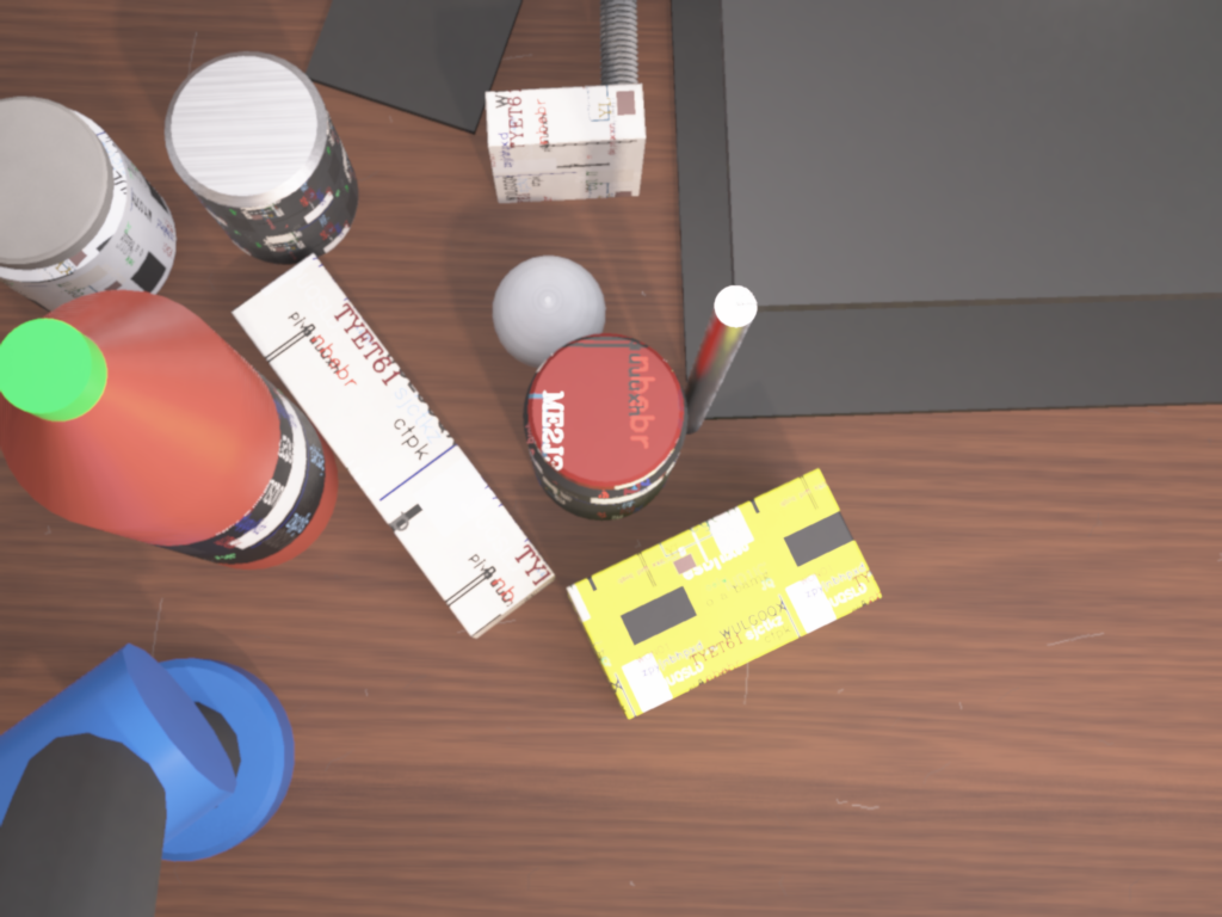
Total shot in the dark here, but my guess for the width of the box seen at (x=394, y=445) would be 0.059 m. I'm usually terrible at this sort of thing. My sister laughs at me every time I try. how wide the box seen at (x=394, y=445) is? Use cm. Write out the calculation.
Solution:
Distance from the camera ≈ 76.3 cm
Edge pixels: (353, 475), (434, 415)
Span in the image = sqrt((434 - 353)^2 + (475 - 415)^2) = 101 px
Focal length ≈ 1550 px
Actual span = distance from the camera * span in the image / focal length = 76.3 * 101 / 1550 = 5.0 cm
